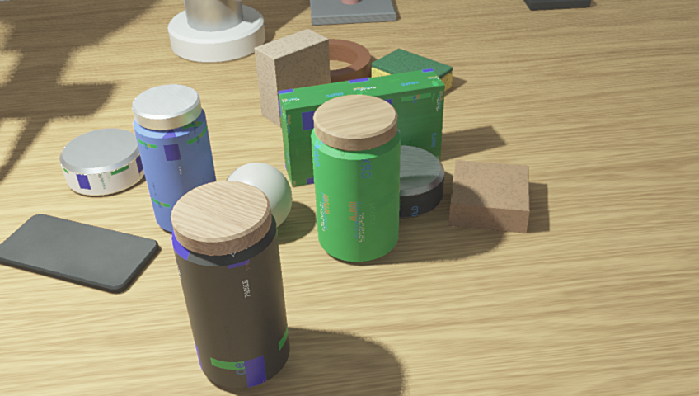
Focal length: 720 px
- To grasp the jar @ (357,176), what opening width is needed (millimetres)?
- 73 millimetres
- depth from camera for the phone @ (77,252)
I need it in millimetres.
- 666 millimetres
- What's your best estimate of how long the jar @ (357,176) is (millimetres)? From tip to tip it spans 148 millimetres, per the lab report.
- 148 millimetres
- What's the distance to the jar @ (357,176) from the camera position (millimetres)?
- 596 millimetres
